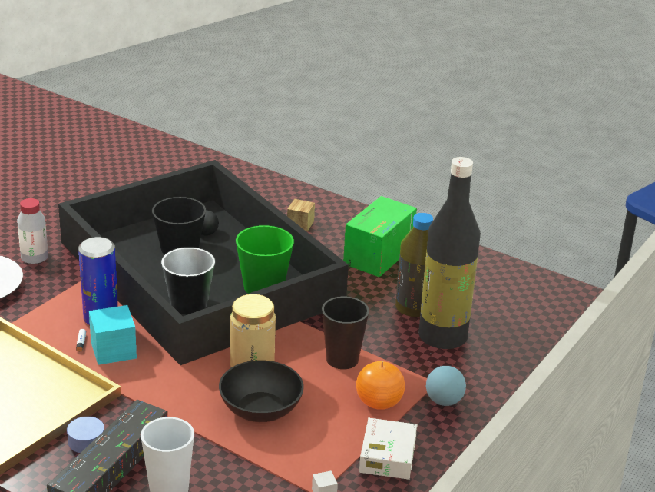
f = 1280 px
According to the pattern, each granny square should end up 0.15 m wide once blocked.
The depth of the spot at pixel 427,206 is 3.9 m.
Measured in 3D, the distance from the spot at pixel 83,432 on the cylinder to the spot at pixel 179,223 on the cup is 0.5 m.
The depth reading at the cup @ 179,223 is 2.1 m.
